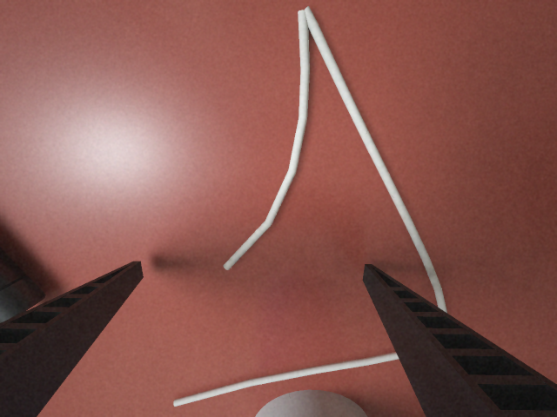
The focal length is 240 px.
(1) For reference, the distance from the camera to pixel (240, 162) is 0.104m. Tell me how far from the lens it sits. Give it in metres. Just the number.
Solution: 0.104
